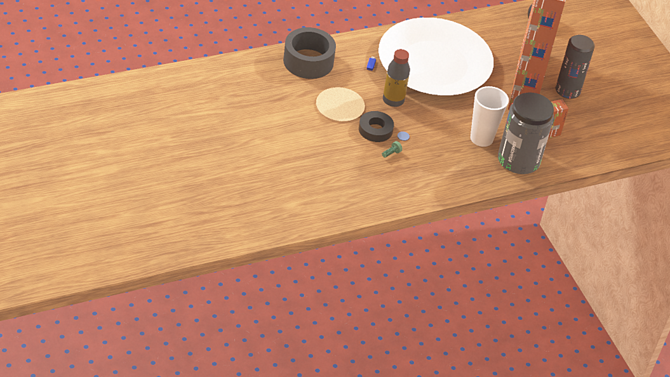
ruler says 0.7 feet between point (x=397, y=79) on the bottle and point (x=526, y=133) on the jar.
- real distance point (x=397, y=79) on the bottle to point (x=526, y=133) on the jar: 0.7 feet
